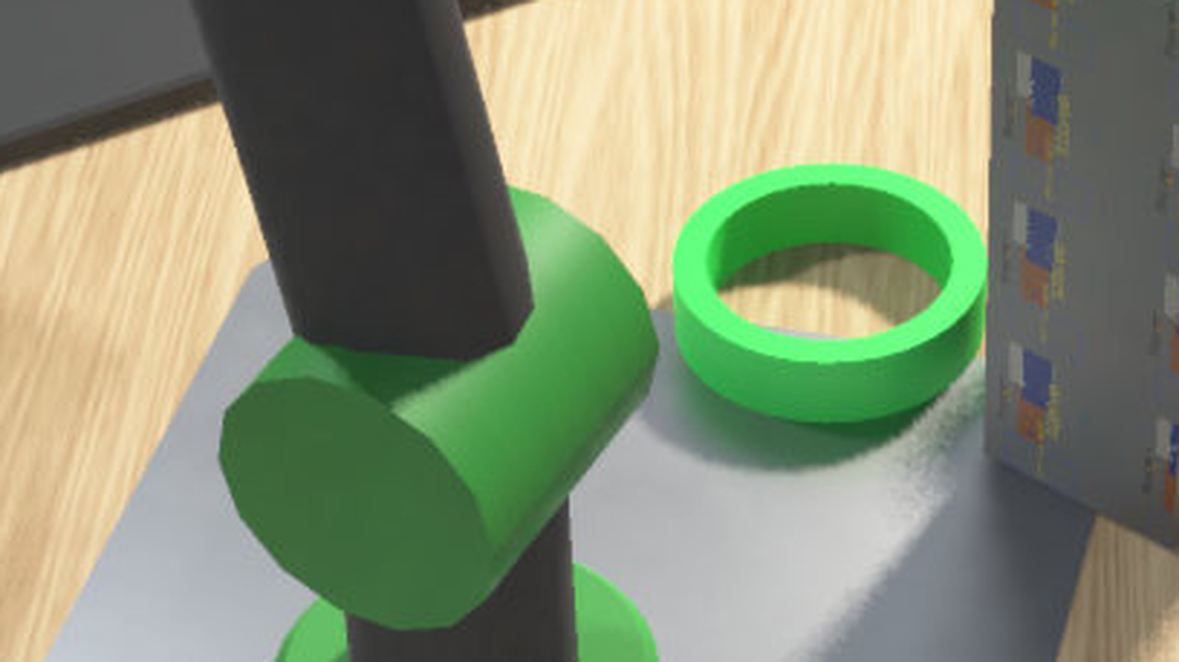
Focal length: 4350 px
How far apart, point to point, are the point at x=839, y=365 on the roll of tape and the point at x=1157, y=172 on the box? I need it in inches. They're about 5.9 in apart.
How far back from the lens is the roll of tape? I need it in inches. Roughly 51.1 in.
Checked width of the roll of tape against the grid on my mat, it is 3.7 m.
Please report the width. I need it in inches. Roughly 3.7 in. The 3.7 m figure must have the wrong number or unit.
